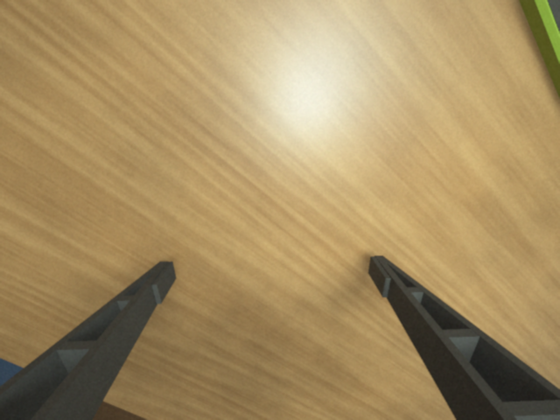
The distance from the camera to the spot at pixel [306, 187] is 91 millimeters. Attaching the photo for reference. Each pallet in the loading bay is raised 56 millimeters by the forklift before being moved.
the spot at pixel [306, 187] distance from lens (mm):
91
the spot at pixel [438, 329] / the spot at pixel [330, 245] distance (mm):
46
